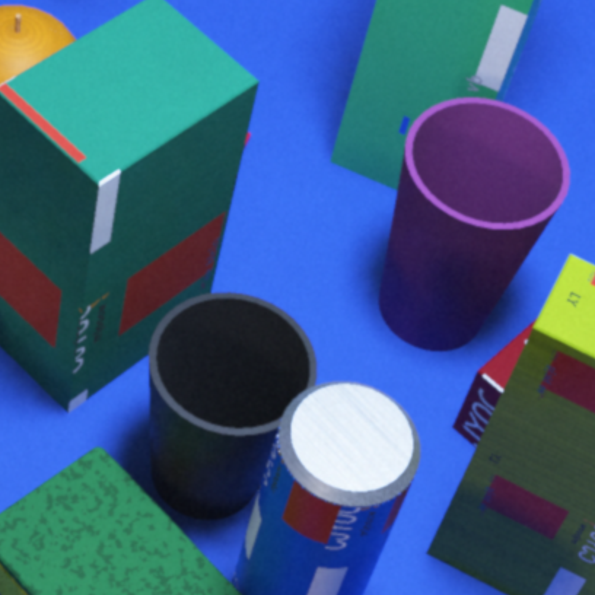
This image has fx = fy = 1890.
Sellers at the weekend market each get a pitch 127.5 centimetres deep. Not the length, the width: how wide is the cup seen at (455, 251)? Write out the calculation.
Depth ≈ 81.2 cm
Endpoints: (398, 184), (521, 263)
Size in the image = sqrt((521 - 398)^2 + (263 - 184)^2) = 146 px
Actual size = depth * size in the image / focal length = 81.2 * 146 / 1890 = 6.3 cm
